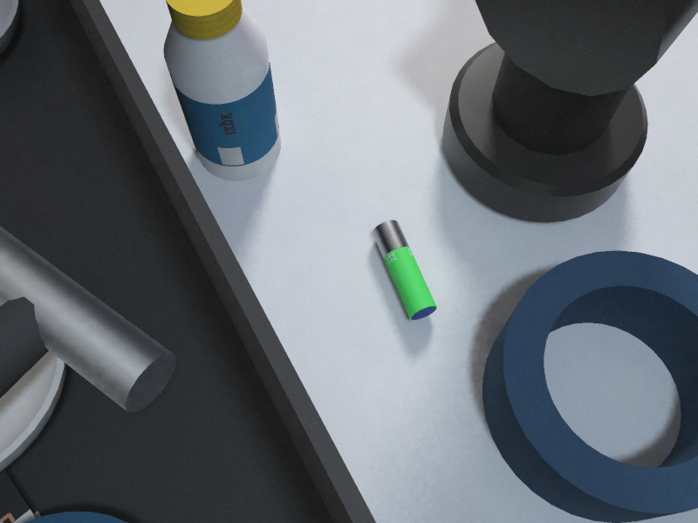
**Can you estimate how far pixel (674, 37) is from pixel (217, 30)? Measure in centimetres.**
17.3 cm

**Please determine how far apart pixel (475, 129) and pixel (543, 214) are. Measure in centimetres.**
5.5 cm

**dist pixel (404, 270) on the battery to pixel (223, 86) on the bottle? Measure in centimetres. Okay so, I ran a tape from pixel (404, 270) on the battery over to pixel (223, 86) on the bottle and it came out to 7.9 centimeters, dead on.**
7.9 cm

